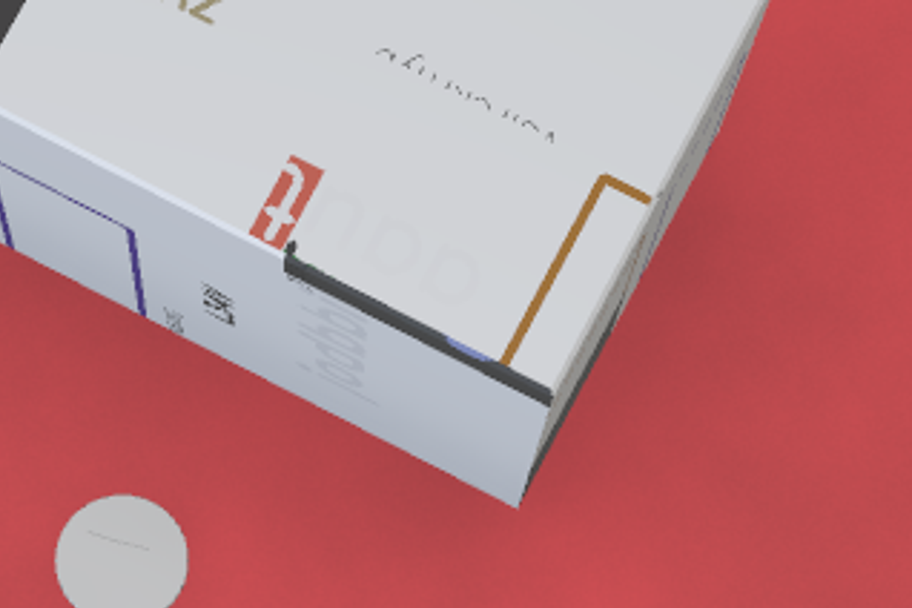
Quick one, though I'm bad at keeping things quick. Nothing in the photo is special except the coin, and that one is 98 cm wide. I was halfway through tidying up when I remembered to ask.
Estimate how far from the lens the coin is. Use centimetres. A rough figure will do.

55 cm.

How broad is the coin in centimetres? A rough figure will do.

About 2 cm, going by the photo. Is 98 cm a typo?

